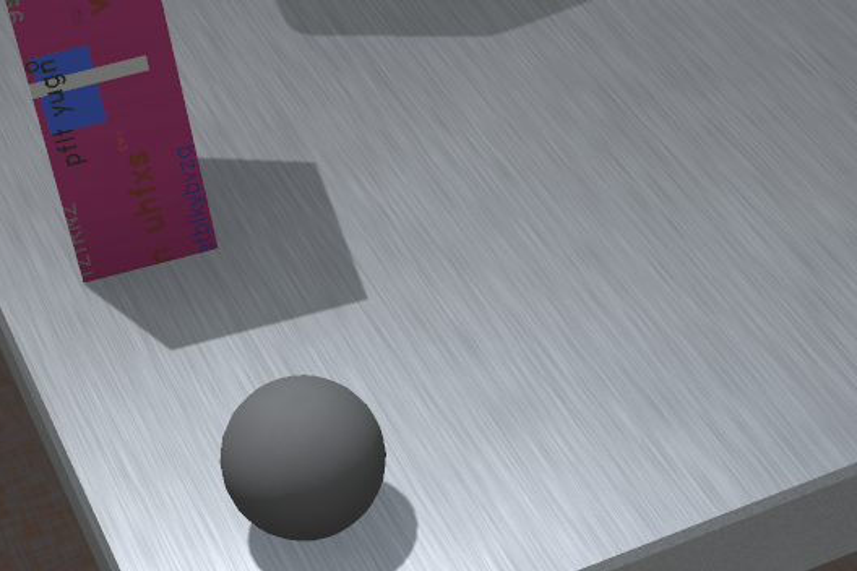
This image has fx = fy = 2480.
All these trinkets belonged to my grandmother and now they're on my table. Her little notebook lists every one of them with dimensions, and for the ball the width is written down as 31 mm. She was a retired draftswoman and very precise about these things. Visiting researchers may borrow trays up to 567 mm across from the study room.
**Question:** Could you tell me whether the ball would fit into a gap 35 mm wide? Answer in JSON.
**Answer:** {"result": true}

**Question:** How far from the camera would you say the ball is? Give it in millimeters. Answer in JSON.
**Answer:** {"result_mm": 461}

